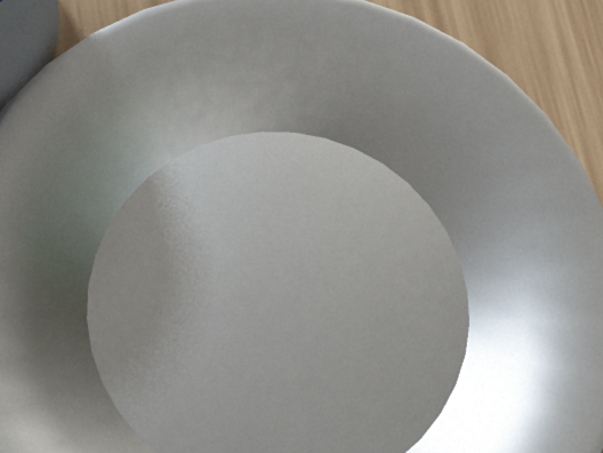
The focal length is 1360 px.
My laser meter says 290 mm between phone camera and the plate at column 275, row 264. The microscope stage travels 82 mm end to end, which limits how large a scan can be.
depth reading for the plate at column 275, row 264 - 290 mm.
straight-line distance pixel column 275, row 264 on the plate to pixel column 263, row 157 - 25 mm.
